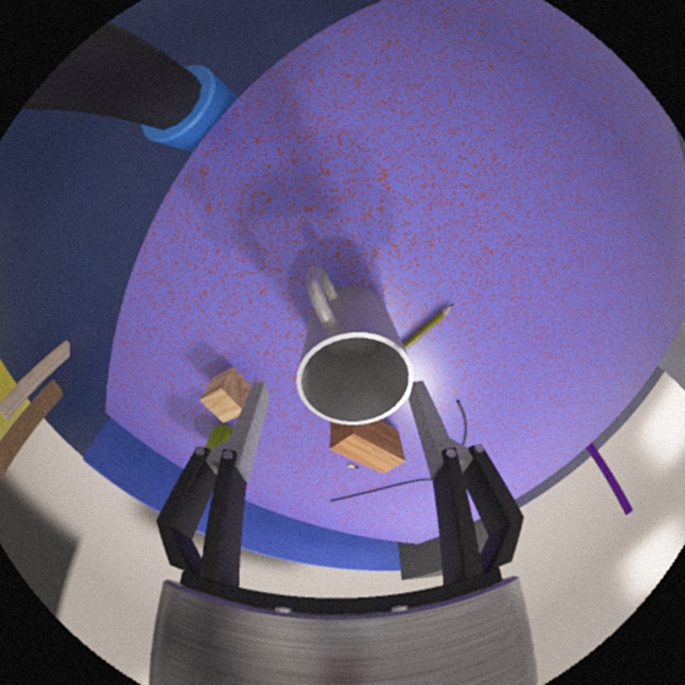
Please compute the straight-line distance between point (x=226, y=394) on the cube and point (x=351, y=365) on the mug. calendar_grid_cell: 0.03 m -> 0.141 m
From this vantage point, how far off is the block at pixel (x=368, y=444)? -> 0.272 m
